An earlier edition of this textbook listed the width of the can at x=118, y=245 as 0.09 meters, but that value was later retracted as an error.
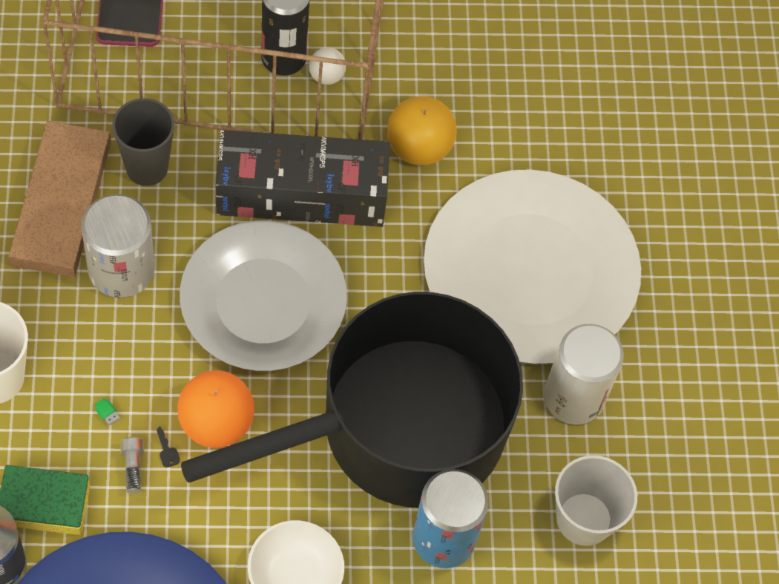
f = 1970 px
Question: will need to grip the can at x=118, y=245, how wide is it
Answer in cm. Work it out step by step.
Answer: Depth ≈ 208.1 cm
Edge pixels: (84, 249), (152, 242)
Span in the image = √((152 − 84)² + (249 − 242)²) = 68 px
Real span = depth × span in the image ÷ focal length = 208.1 × 68 ÷ 1970 = 7.2 cm
